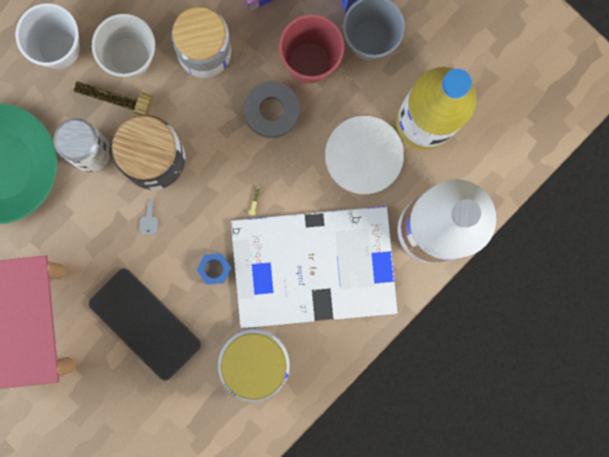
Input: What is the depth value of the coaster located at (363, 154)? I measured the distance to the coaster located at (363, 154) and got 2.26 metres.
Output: 2.26 metres
